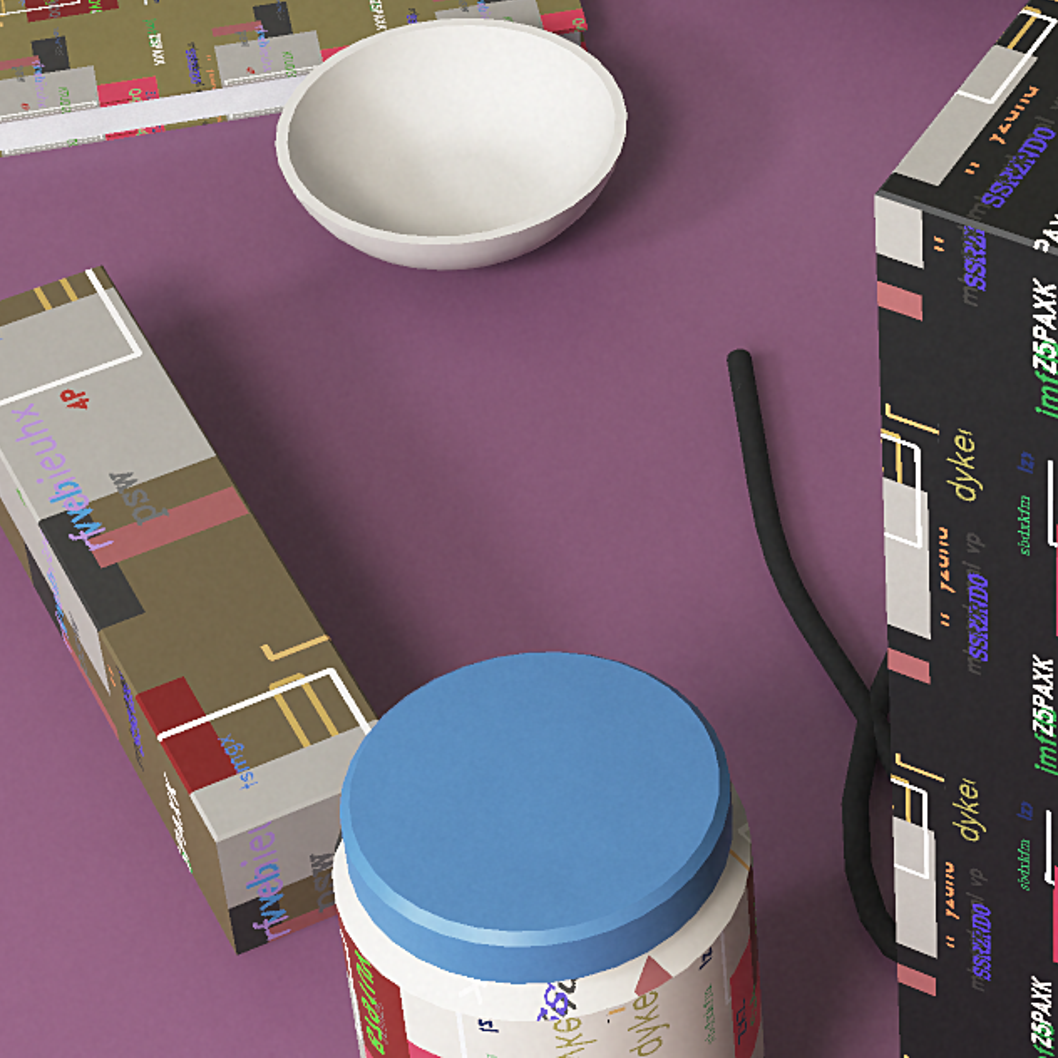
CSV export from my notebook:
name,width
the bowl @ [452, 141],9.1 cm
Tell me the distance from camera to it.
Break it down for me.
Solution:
True size ~ 9.1 cm (from the question)
Endpoints: (277, 144), (621, 144)
Size in the image = 621 - 277 = 344 px
Focal length ~ 4450 px
Distance = focal length * true size / size in the image = 4450 * 9.1 / 344 = 117.7 cm
